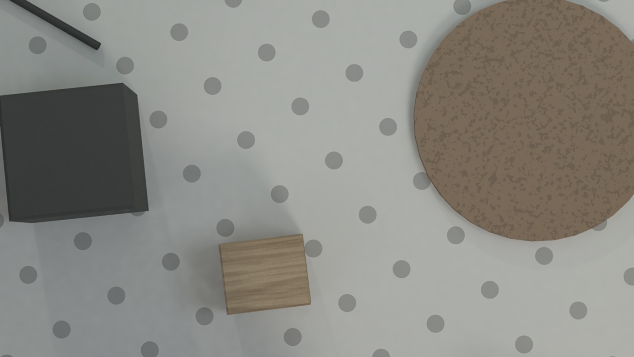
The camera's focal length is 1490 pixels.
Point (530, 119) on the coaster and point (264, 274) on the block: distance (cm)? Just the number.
11.1
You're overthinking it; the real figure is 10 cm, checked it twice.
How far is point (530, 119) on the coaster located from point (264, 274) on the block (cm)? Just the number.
10
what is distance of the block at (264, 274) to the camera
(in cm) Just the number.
45
